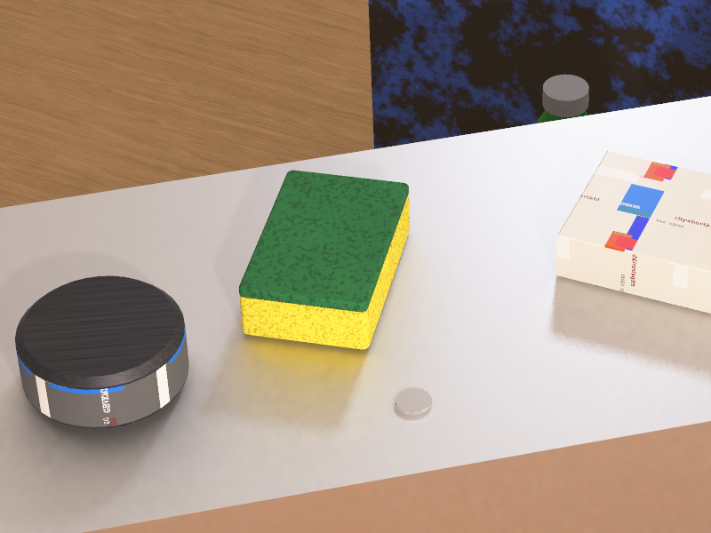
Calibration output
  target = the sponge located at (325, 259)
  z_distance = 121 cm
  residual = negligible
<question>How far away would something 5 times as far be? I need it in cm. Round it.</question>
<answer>605 cm</answer>
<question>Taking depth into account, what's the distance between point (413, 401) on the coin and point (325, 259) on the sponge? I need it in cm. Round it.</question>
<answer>9 cm</answer>
